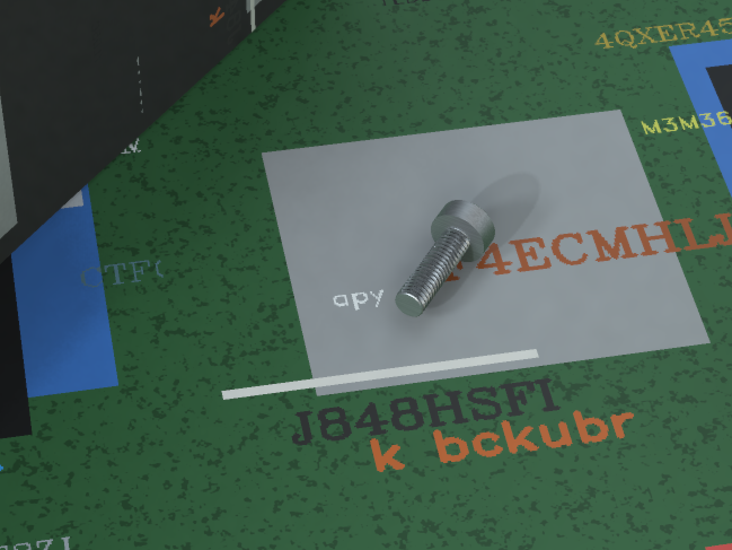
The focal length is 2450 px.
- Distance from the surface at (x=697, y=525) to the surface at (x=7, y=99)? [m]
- Approx. 0.12 meters.
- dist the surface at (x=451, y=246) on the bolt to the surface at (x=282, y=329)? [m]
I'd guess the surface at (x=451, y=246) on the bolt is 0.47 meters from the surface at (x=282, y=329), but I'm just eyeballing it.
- Approx. 0.03 meters.
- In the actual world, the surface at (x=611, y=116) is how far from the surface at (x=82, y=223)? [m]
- Approx. 0.09 meters.
